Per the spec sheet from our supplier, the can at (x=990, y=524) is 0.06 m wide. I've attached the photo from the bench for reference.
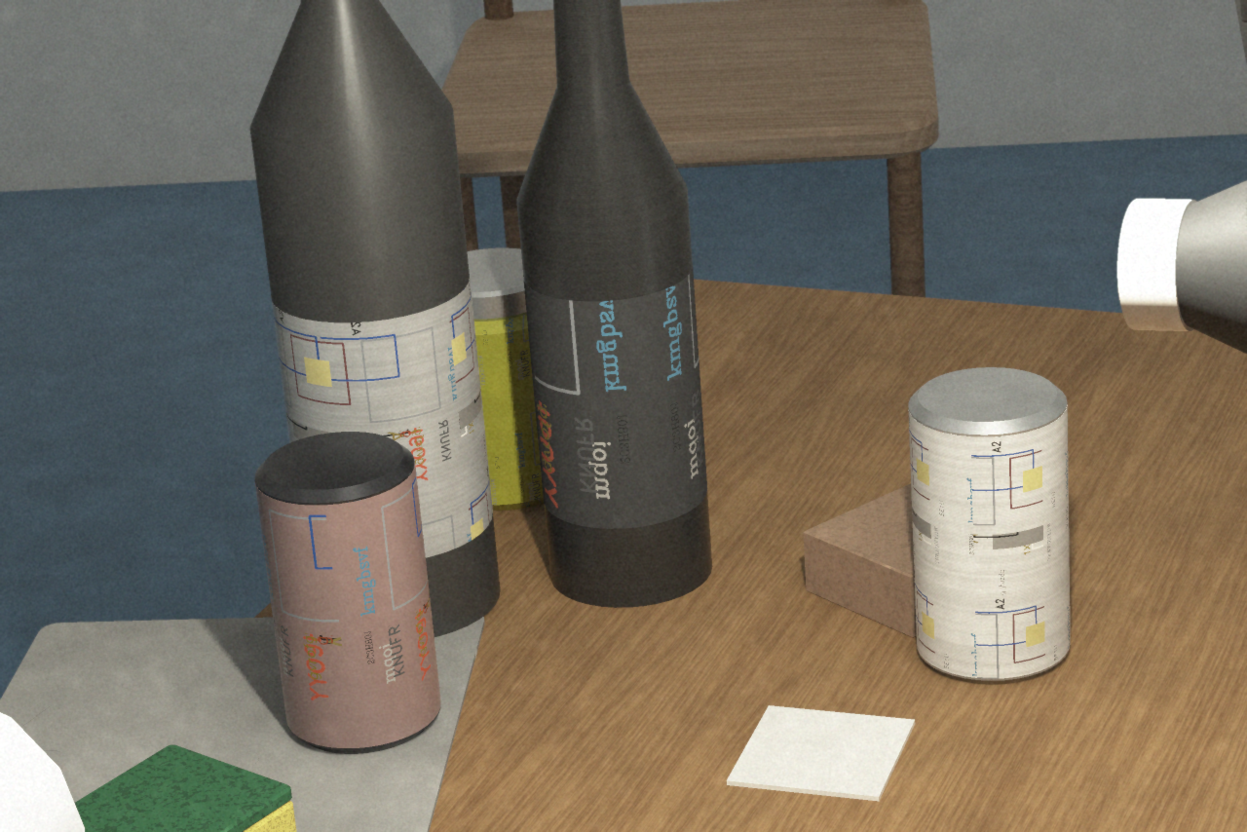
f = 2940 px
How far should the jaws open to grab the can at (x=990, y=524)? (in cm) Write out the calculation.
Real span: about 6.0 cm (from the question)
There's nothing to calculate: the width is 6.0 cm.
